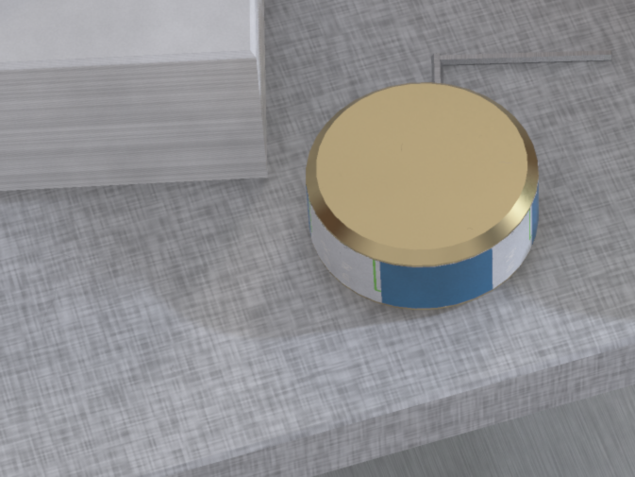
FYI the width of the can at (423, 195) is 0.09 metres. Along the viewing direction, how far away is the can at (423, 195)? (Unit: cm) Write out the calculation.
Real size ≈ 9.0 cm (given)
Edges: (307, 195), (538, 195)
Size in pixels = 538 - 307 = 231 px
Focal length ≈ 3450 px
Depth = focal length × real size / size in pixels = 3450 × 9.0 / 231 = 134.4 cm
